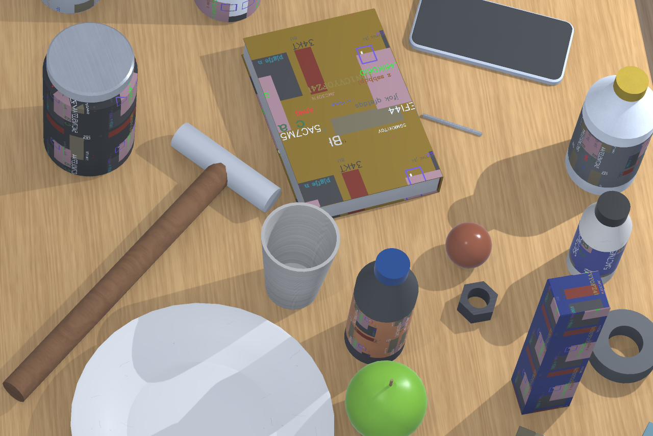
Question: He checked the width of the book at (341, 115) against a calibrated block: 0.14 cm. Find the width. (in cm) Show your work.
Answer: 0.14 cm can't be right, so I'll go by the picture.
Depth ~ 230.9 cm
Edges: (273, 140), (407, 90)
Span in the image = sqrt((407 - 273)**2 + (140 - 90)**2) = 143 px
Focal length ~ 2450 px
True span = depth * span in the image / focal length = 230.9 * 143 / 2450 = 13.5 cm
